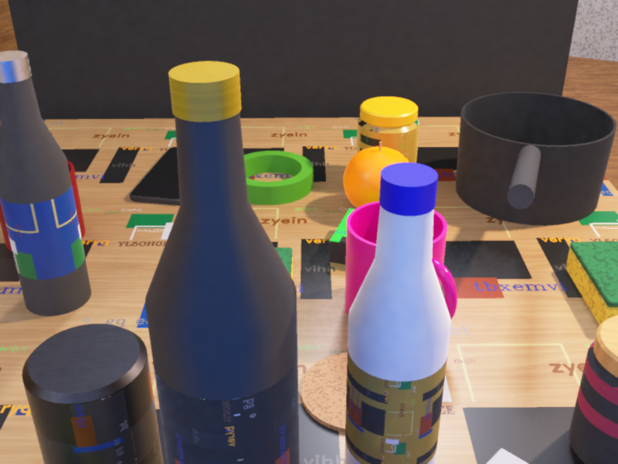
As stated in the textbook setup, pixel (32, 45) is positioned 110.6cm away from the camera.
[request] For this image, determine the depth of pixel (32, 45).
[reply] 110.6cm.
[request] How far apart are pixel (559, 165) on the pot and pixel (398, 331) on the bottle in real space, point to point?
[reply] 45.7cm.
